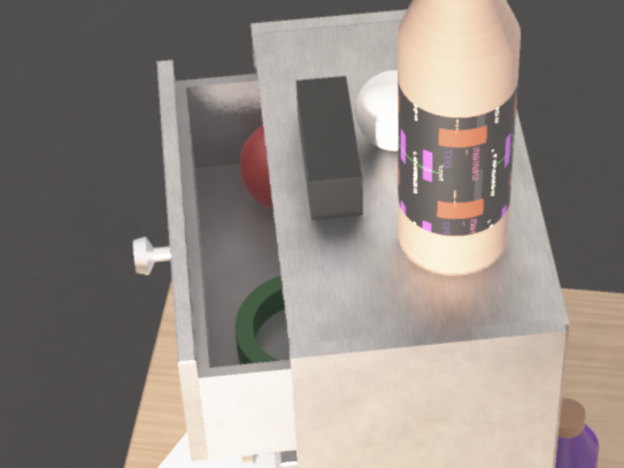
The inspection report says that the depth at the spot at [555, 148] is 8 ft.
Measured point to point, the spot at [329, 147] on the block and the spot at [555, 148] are 4 ft apart.
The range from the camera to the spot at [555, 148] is 8 ft.
